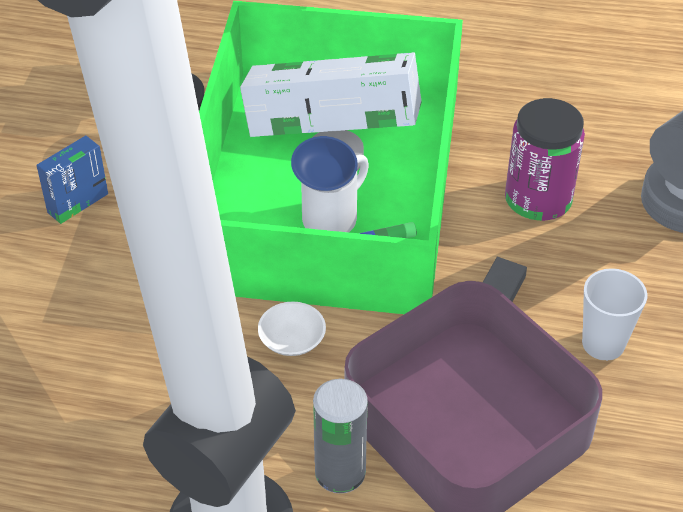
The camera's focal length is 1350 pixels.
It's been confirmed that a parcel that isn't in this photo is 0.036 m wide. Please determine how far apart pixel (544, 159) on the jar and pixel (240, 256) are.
Approx. 0.373 m

